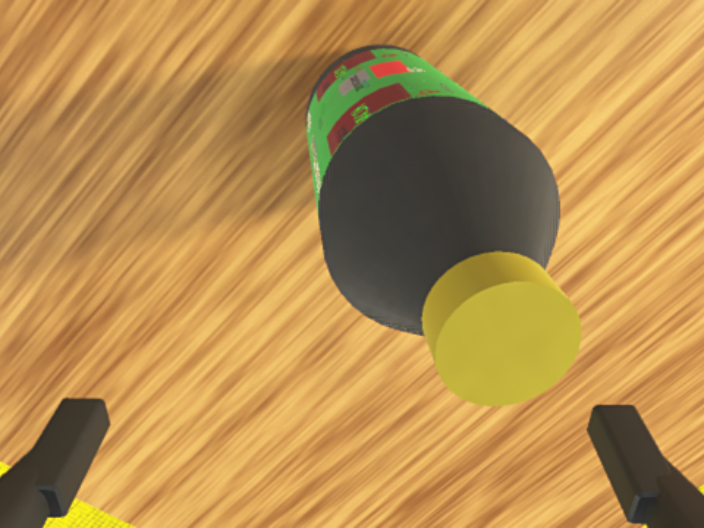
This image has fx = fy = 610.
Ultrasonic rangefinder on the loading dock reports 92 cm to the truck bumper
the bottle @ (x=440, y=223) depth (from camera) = 13.8 cm
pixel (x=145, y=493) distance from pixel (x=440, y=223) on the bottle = 32 cm
